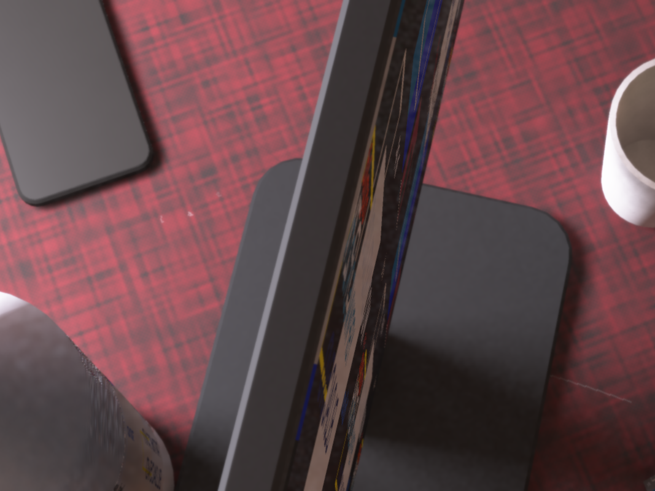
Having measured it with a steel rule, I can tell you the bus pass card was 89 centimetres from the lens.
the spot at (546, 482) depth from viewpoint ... 70 centimetres
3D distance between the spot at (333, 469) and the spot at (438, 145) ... 43 centimetres
